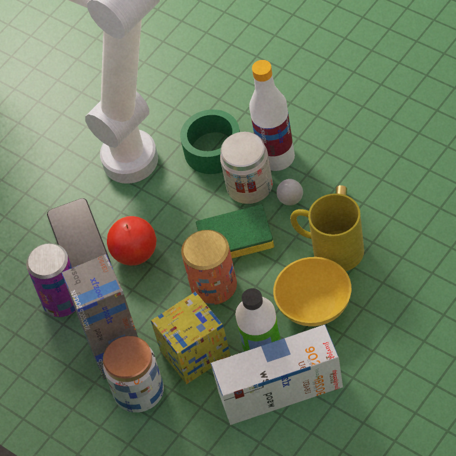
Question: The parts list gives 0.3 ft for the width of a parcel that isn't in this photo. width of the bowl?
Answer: Approx. 0.4 ft.

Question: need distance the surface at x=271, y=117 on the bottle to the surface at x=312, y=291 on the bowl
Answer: Approx. 0.9 ft.

